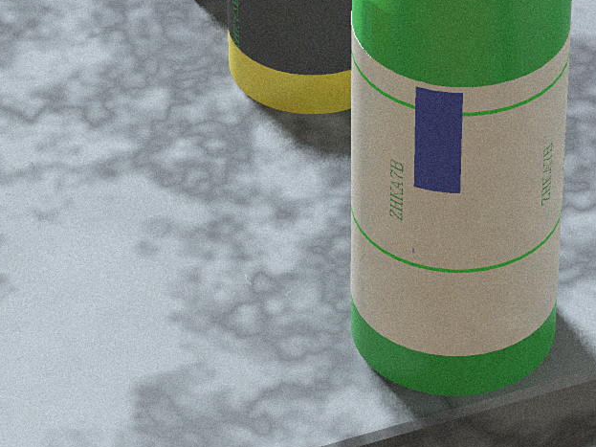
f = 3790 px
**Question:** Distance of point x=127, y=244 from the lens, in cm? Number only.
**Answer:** 109

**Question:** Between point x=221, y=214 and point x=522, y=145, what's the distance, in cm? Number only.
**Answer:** 14

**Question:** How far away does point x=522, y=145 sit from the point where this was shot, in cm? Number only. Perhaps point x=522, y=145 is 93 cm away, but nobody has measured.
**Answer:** 99

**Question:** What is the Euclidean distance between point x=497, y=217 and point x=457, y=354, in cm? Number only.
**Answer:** 5

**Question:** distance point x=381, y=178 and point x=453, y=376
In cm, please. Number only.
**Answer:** 7

